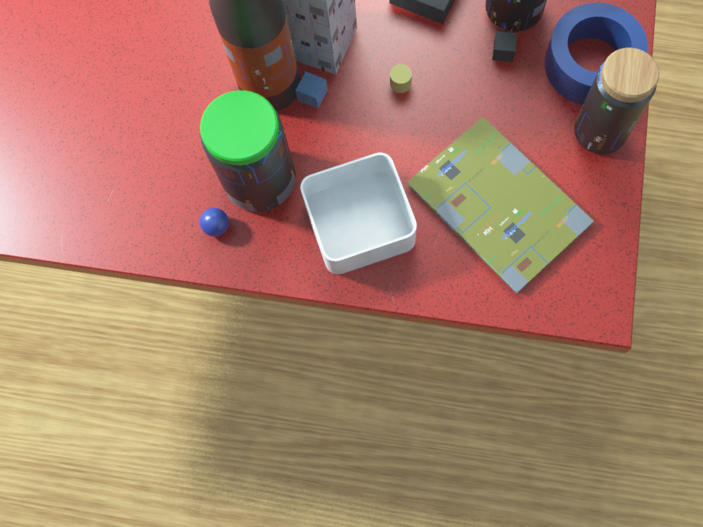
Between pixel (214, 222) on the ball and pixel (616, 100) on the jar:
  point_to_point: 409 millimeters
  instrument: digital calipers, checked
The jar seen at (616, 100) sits 801 millimeters from the camera.
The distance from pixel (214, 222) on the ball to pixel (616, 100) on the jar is 409 millimeters.
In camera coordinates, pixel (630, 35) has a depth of 901 millimeters.
